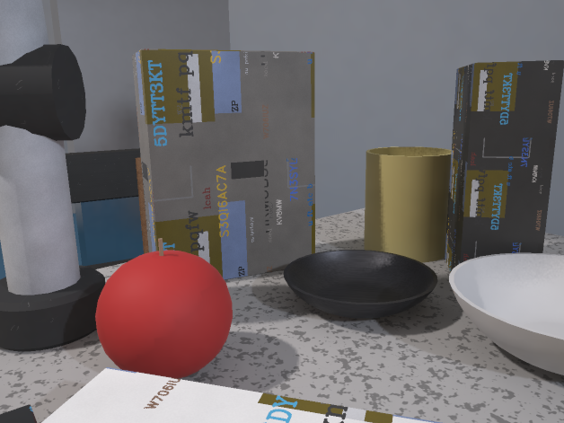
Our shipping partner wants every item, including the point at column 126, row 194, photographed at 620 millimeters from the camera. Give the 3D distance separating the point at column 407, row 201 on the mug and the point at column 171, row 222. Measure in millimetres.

222 millimeters

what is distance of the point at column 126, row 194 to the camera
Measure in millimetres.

1671 millimeters

